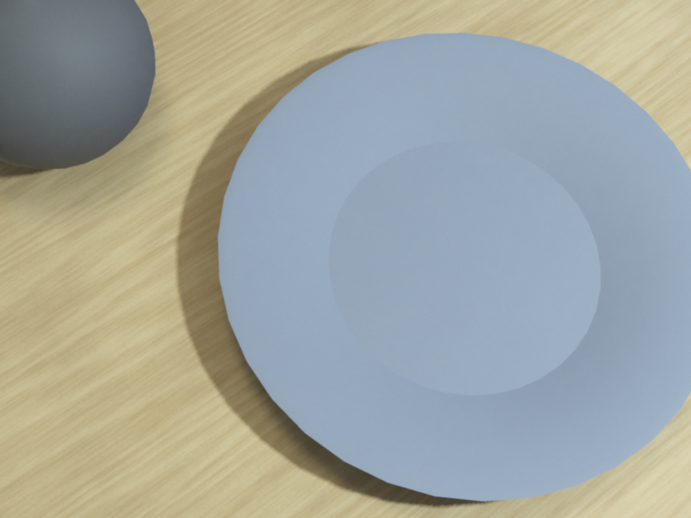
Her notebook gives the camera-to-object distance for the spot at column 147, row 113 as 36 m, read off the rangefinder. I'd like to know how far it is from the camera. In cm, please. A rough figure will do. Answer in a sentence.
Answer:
I think there's been a mix-up: it looks like 36 centimeters, not 36 m.
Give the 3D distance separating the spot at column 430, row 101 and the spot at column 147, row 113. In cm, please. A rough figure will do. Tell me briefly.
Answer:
Roughly 10 centimeters in a straight line.
